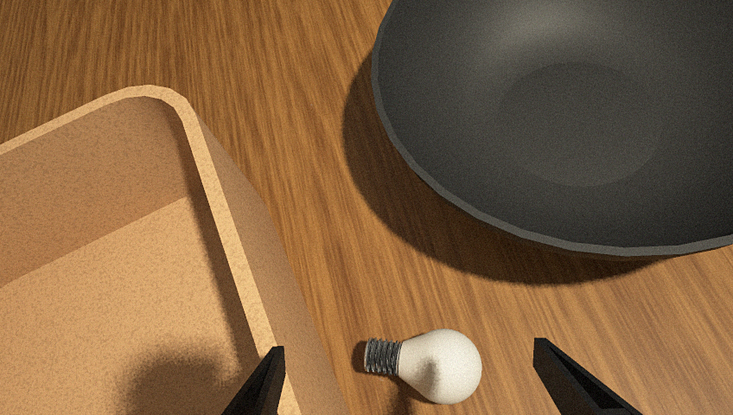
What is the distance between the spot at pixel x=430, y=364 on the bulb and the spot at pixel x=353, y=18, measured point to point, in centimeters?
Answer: 22.4 cm
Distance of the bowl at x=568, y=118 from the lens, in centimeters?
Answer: 24.7 cm
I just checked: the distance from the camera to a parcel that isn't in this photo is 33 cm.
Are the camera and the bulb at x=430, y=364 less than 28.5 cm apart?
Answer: yes
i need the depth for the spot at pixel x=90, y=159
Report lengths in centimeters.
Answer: 22.5 cm
